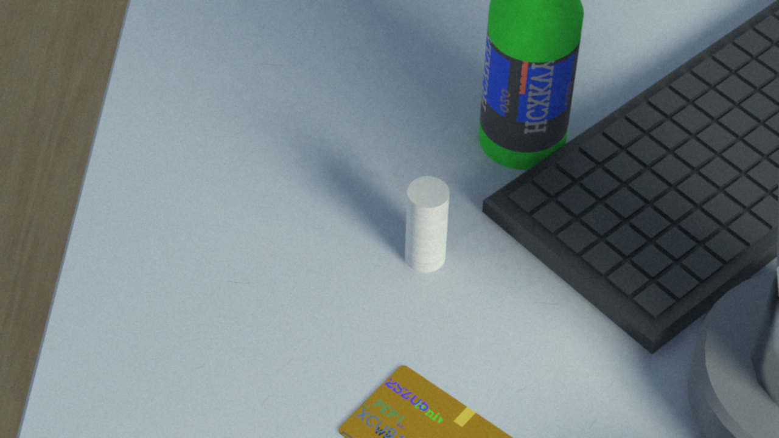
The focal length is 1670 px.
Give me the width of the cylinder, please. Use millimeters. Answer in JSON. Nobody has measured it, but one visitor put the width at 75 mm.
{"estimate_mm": 22}
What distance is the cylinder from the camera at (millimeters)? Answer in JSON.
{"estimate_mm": 880}
